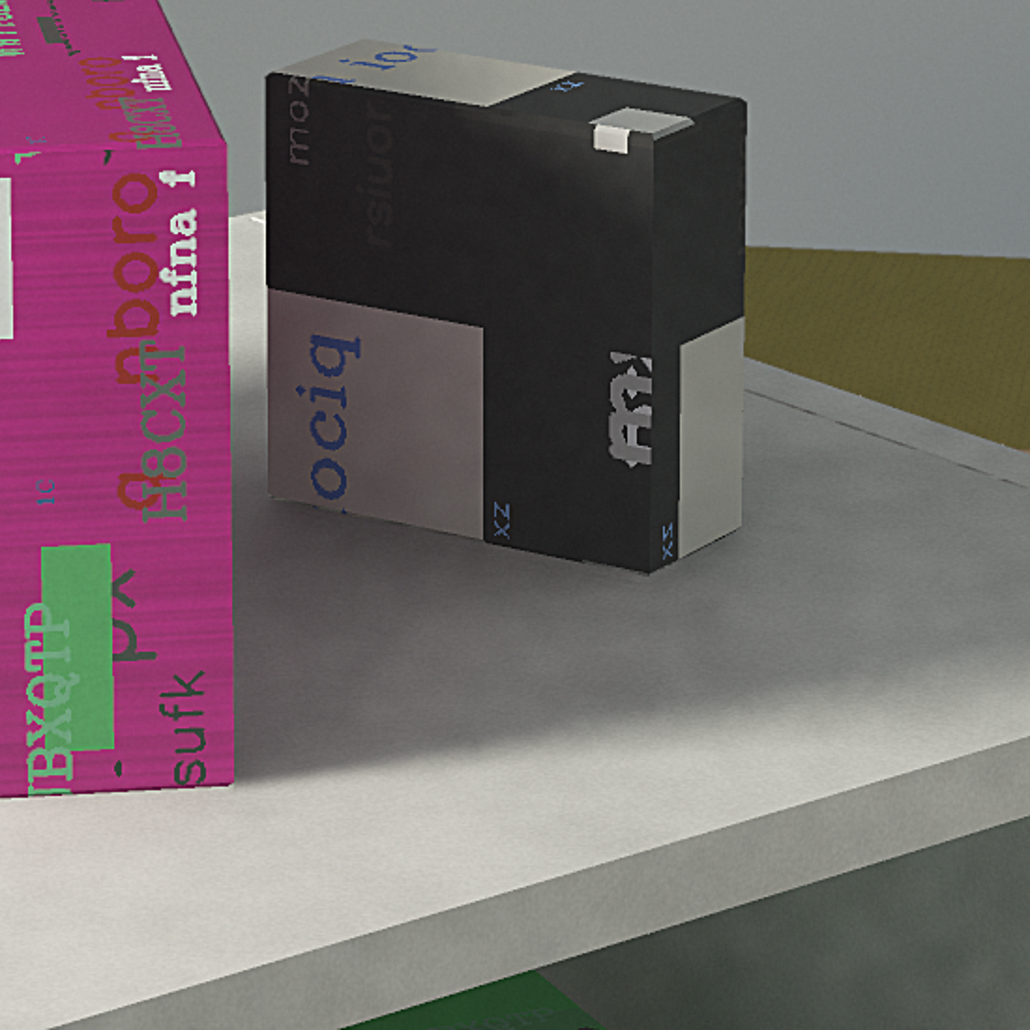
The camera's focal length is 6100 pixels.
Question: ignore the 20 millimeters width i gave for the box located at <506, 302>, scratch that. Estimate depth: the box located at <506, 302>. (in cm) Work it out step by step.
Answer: True size ≈ 7.7 cm
Opposite edges: (267, 304), (743, 311)
Size in the image = √((743 - 267)² + (311 - 304)²) = 476 px
Depth = focal length × true size / size in the image = 6100 × 7.7 / 476 = 98.7 cm
